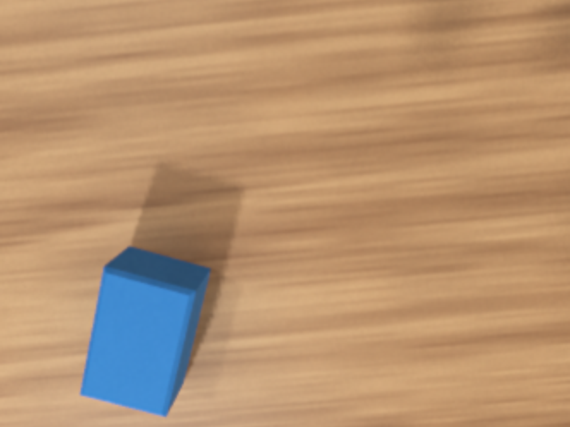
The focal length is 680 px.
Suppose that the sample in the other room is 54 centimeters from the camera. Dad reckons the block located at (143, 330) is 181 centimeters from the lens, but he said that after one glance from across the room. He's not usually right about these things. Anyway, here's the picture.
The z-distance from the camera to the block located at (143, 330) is 16 centimeters.
